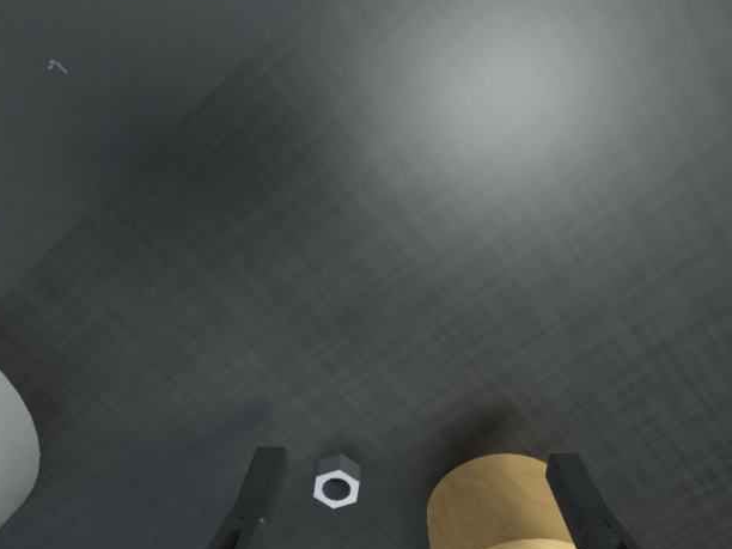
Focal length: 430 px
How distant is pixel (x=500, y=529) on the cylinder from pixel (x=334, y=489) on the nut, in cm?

6.4

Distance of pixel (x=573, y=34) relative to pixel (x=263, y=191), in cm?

10.1

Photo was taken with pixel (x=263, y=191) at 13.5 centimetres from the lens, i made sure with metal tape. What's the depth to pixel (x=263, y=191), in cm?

13.5

